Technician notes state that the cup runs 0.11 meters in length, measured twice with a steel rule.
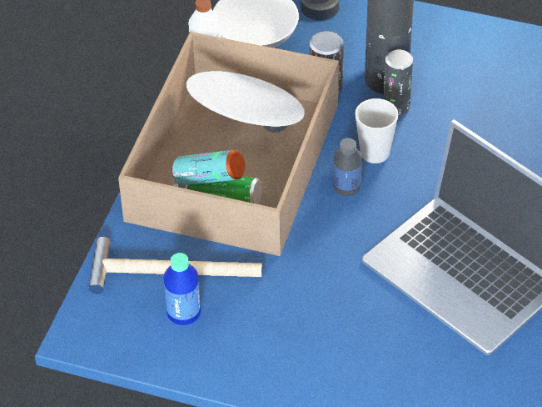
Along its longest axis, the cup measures 0.11 meters.
